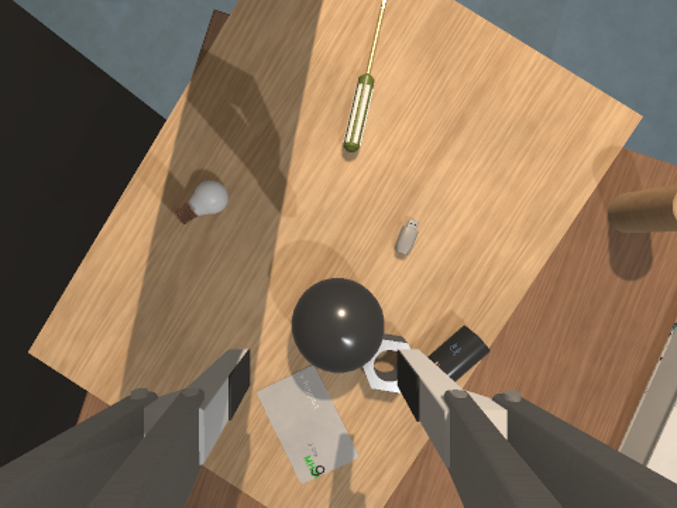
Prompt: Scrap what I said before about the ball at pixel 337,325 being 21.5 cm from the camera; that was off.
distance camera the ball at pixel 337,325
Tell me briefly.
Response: I'd say 21.3 cm.

